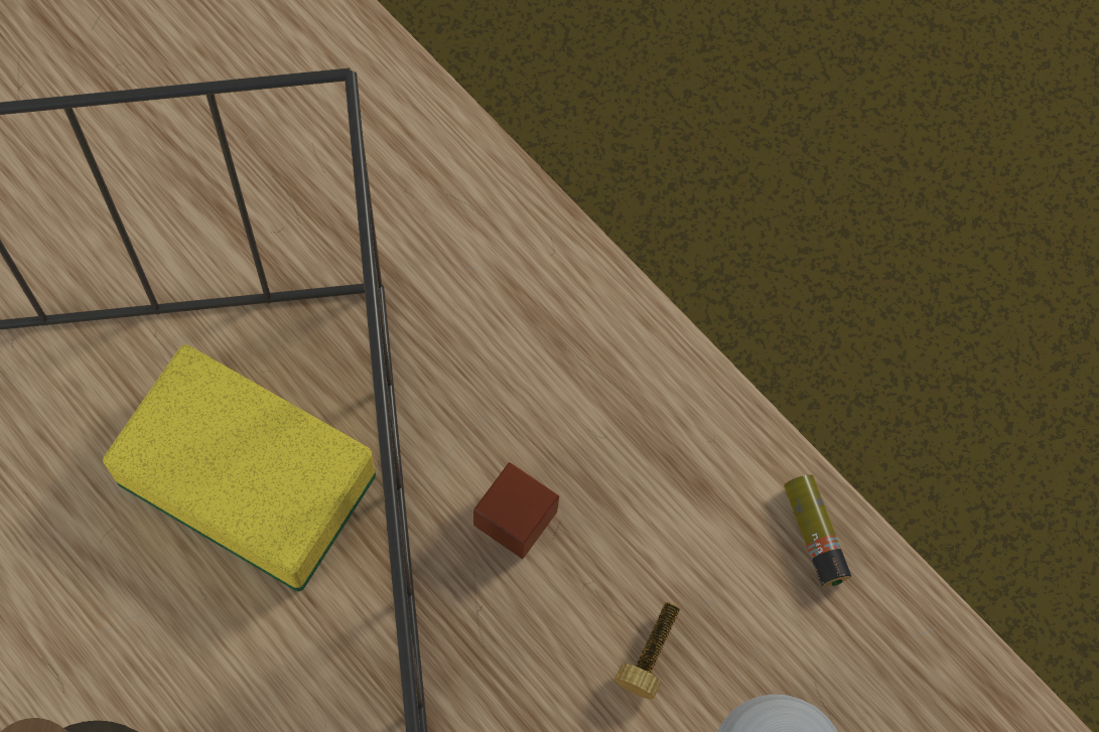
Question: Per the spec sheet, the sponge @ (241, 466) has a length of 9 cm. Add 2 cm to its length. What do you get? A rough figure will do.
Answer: Going by the figure you gave, it's 11 cm.

